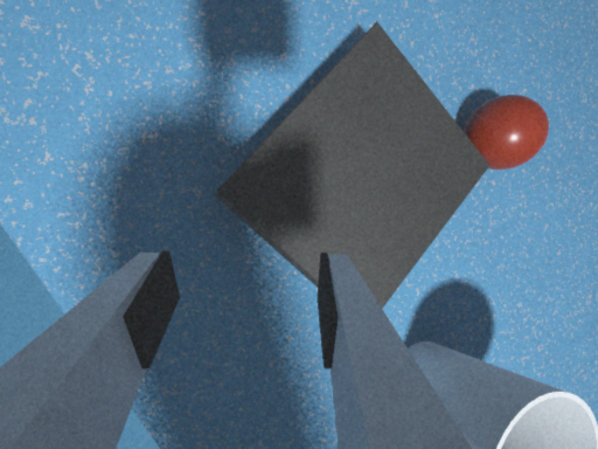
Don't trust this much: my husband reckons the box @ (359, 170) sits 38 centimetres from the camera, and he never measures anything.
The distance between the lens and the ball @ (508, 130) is 23 centimetres.
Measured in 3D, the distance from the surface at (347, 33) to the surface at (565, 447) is 32.3 centimetres.
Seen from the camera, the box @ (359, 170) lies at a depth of 20.2 centimetres.
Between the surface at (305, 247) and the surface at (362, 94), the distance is 10.4 centimetres.
